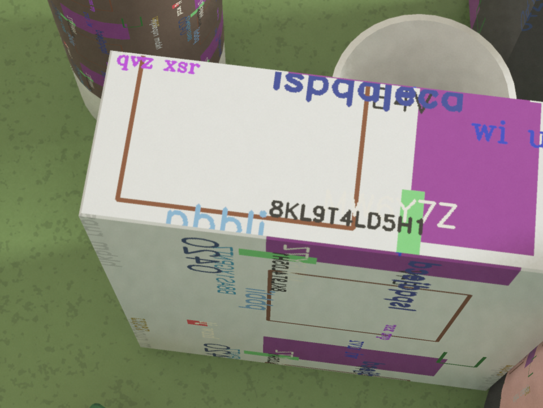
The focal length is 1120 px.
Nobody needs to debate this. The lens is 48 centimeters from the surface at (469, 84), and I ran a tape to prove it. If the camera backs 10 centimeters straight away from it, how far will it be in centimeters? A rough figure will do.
58
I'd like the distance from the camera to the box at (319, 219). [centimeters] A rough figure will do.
32
